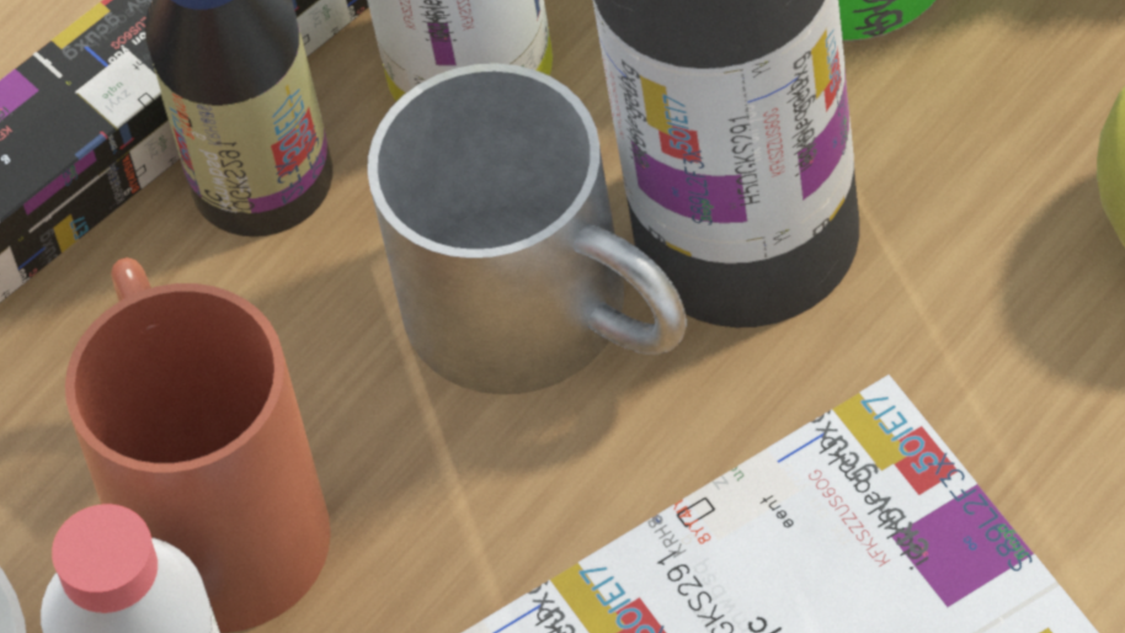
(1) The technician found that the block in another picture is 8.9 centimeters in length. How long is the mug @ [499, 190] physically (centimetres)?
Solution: About 11 centimeters, I think.
